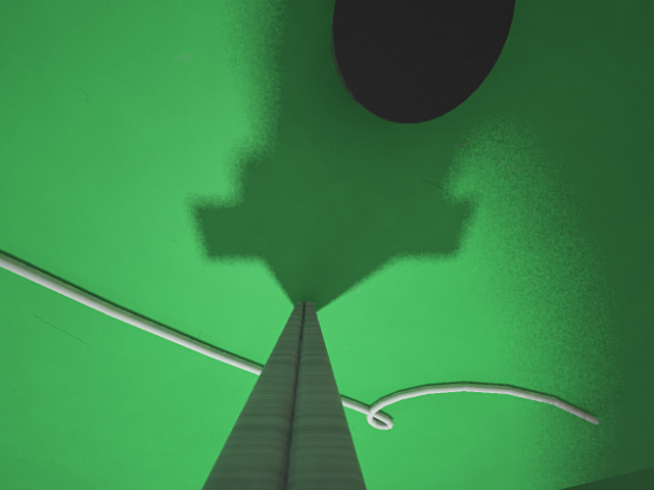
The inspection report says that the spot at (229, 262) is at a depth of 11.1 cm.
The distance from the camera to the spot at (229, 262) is 11.1 cm.
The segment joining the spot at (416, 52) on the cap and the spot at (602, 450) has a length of 32.2 cm.
